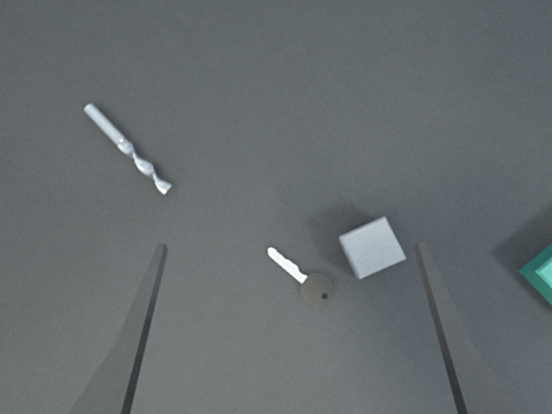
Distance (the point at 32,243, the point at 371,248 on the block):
10in
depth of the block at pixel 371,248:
9in
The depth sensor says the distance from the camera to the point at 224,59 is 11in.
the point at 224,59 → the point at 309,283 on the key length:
7in
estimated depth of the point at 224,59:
11in
